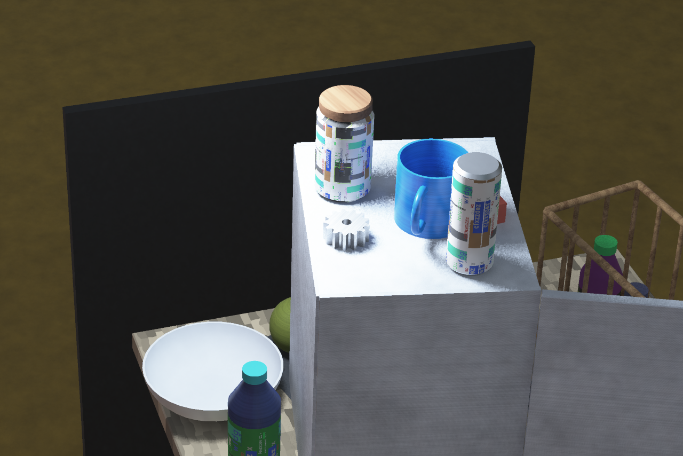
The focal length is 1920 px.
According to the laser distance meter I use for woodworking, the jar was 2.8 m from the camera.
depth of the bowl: 3.3 m.
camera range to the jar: 2.8 m.
